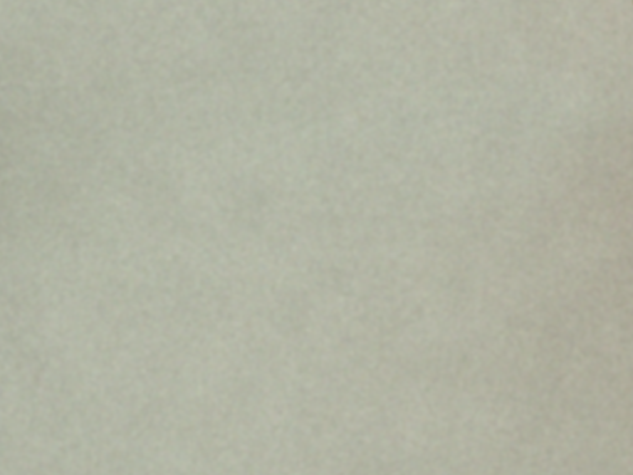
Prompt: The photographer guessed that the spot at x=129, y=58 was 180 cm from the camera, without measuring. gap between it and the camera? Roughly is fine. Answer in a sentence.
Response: I'd estimate 157 cm.

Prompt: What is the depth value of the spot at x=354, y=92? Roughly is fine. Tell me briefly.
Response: About 140 cm from the camera.

